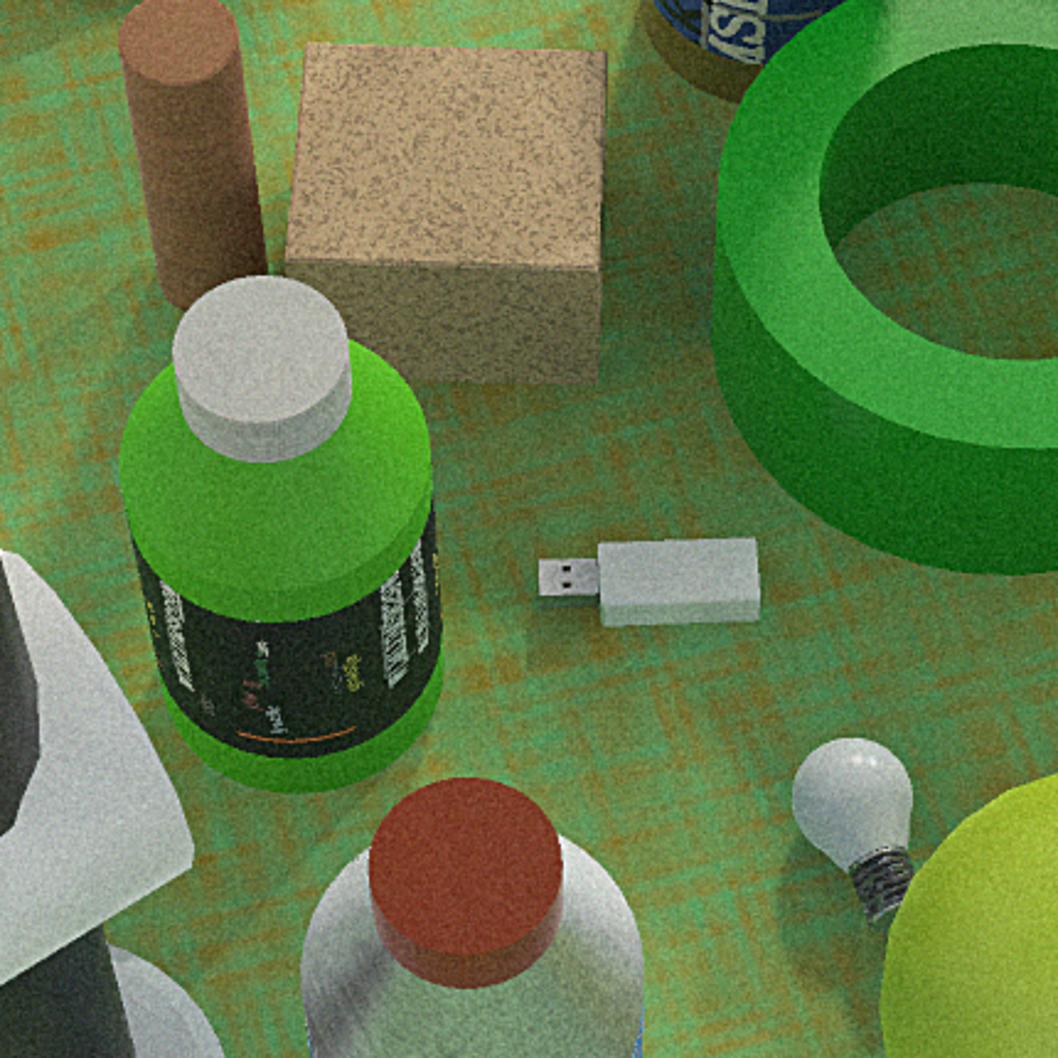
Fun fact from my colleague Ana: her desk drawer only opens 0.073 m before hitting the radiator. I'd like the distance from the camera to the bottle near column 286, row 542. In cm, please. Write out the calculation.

Real size ~ 5.3 cm
Edges: (134, 548), (433, 520)
Apparent size = sqrt((433 - 134)**2 + (548 - 520)**2) = 300 px
Focal length ~ 3810 px
Depth = focal length * real size / apparent size = 3810 * 5.3 / 300 = 67.3 cm
